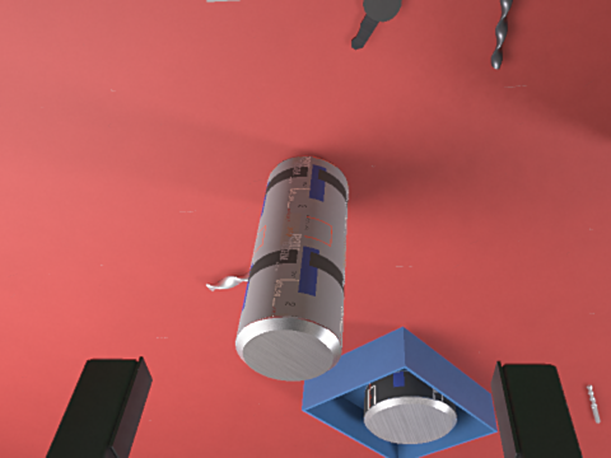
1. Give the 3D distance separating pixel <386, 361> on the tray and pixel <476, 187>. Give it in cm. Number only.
17.6
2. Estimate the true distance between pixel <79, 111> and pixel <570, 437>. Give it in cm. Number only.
32.7
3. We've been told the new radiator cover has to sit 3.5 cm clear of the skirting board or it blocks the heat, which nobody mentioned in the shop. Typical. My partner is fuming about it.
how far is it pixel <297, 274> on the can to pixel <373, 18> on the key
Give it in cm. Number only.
13.8
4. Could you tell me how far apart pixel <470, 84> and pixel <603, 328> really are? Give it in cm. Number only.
26.9
